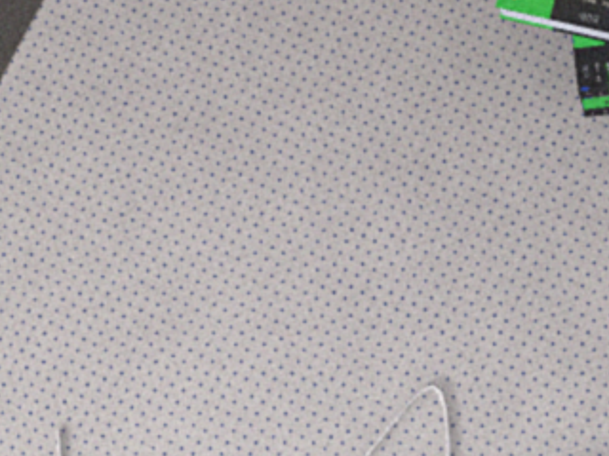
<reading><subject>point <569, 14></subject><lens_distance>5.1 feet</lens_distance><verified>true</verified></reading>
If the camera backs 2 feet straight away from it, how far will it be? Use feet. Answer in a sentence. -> That comes to 7.1 feet.
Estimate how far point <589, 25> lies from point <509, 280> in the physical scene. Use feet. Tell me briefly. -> 0.6 feet
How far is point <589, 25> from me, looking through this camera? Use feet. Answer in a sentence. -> It's 5.1 feet away.
